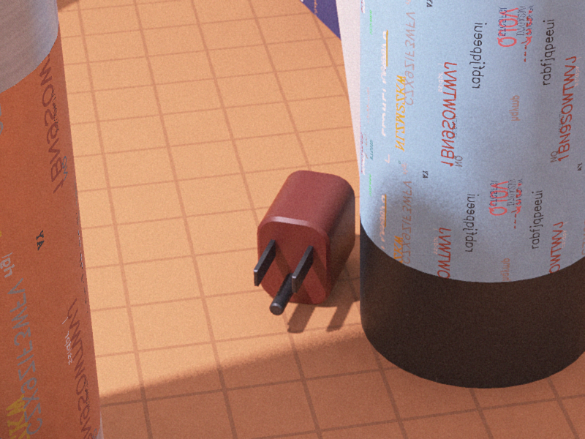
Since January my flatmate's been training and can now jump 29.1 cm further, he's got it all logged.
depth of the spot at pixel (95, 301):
56.6 cm
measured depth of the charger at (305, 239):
54.7 cm
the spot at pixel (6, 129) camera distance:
37.2 cm
